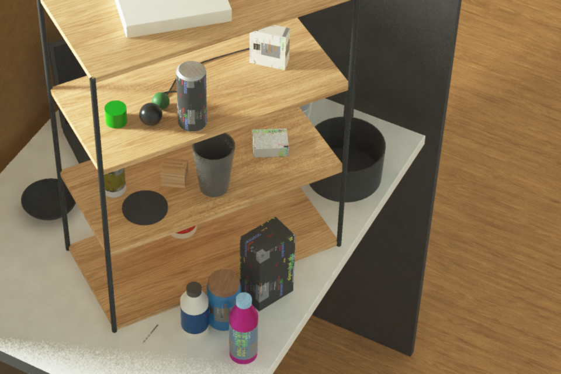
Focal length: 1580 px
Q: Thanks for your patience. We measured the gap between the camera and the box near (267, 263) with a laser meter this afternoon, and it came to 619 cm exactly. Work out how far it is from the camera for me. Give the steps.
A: Depth ≈ 619.0 cm (from the question)
Answer: 619.0 cm
